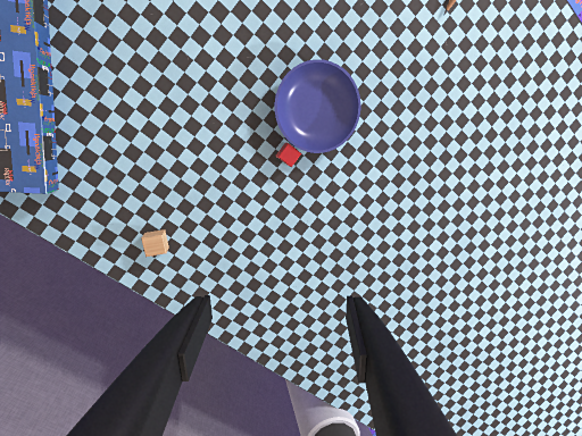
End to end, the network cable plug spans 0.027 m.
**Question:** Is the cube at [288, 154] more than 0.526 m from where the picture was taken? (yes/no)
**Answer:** no

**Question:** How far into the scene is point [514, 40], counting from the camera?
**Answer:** Approximately 0.456 m.

